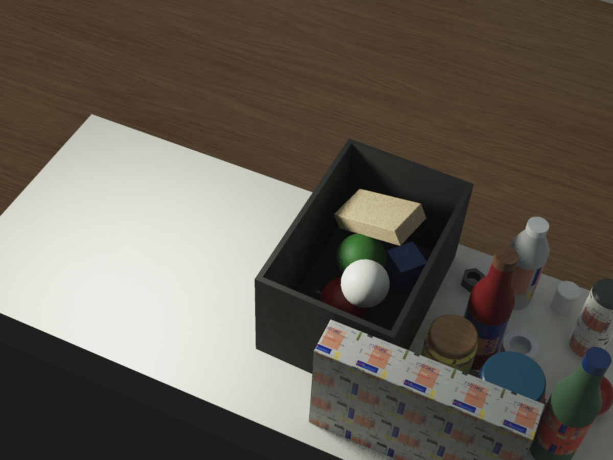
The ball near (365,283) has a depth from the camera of 121.8 centimetres.
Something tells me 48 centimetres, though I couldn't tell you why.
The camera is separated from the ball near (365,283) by 121.8 centimetres.
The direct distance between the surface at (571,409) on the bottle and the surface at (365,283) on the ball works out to 30.6 centimetres.
